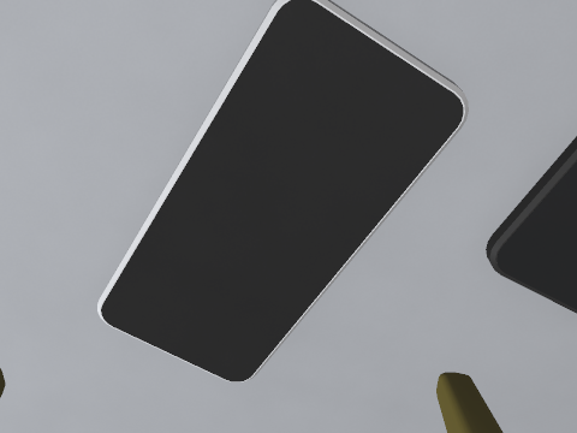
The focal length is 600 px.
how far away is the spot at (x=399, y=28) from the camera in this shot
18.5 cm
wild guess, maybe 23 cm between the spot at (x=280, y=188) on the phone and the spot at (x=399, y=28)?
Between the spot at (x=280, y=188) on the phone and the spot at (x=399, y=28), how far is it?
6.3 cm
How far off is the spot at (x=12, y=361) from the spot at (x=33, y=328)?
2.2 cm
